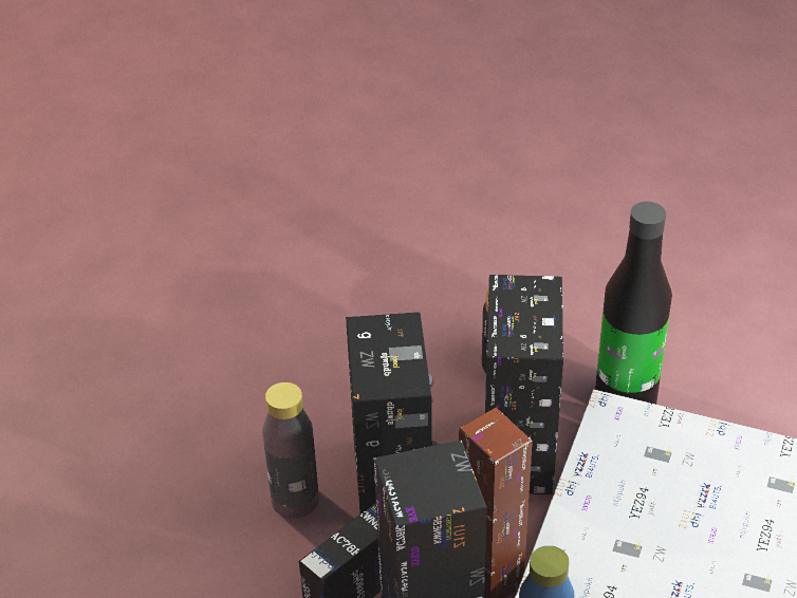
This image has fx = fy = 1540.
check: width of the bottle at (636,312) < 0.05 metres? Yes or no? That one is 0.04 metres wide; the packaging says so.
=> Yes.
